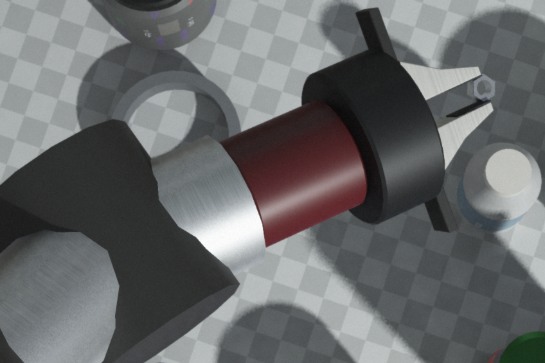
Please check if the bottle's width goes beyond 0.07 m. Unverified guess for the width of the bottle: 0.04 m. No
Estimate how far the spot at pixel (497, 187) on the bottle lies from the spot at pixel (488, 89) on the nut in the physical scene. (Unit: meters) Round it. Roughly 0.22 m
